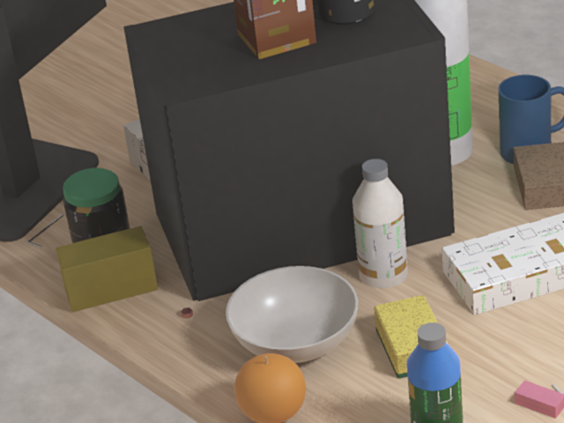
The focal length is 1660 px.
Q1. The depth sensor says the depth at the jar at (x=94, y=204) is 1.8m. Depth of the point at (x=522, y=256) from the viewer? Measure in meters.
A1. 1.72m

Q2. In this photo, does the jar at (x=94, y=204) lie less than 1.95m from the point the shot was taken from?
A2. yep

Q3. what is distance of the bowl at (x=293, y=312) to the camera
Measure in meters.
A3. 1.73m

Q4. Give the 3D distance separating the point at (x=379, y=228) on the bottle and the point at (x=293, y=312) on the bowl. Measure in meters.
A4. 0.13m

